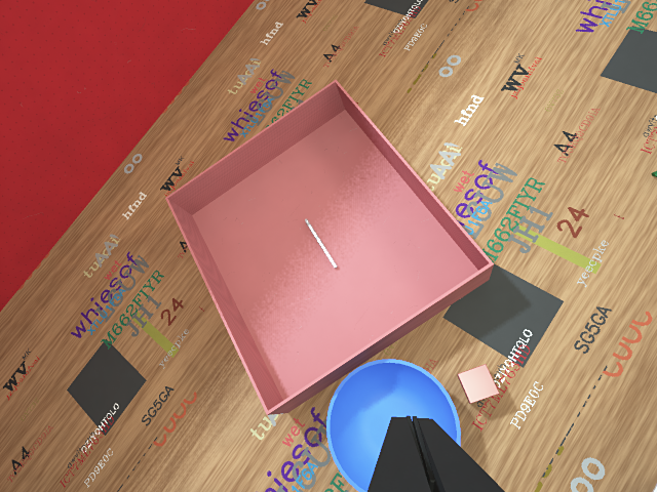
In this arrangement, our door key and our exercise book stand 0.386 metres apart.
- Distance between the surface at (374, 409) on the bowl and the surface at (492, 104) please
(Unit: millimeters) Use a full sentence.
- The vector from the surface at (374, 409) on the bowl to the surface at (492, 104) has a length of 335 mm.
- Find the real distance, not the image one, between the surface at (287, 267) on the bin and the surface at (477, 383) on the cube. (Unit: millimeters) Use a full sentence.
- The Euclidean distance from the surface at (287, 267) on the bin to the surface at (477, 383) on the cube measures 214 mm.
